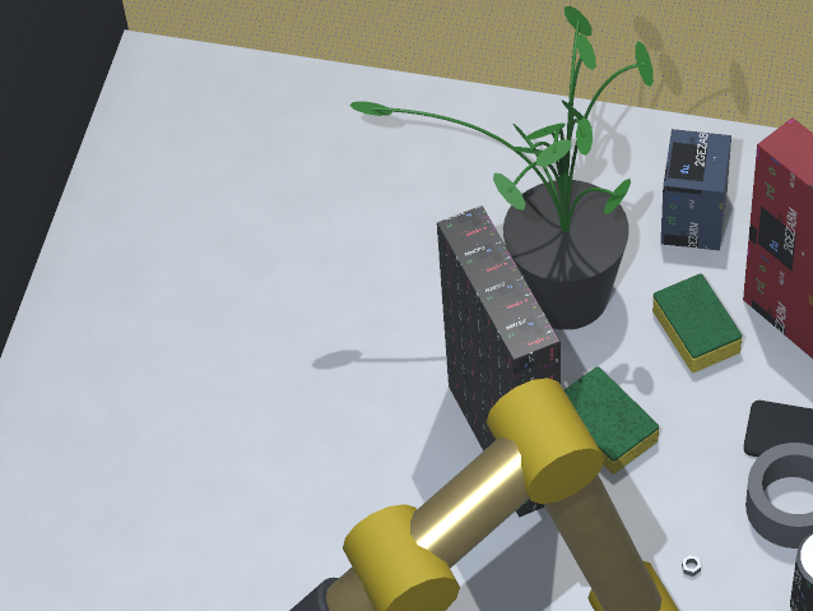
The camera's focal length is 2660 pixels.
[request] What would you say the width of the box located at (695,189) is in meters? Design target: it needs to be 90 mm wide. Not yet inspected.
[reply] 0.07
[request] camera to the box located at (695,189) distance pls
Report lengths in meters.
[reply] 3.07
